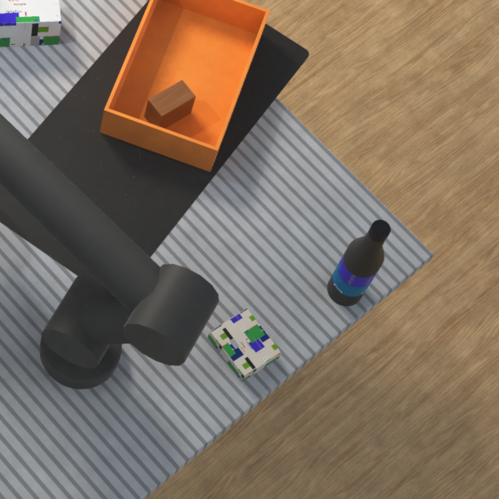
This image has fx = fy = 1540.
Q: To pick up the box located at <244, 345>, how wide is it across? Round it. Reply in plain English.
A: roughly 8 cm
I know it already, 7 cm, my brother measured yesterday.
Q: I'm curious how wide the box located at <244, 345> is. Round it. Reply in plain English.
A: It's 7 cm.
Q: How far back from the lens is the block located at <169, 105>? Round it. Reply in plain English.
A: It's 221 cm away.
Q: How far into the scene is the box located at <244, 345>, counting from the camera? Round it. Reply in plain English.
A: 209 cm.
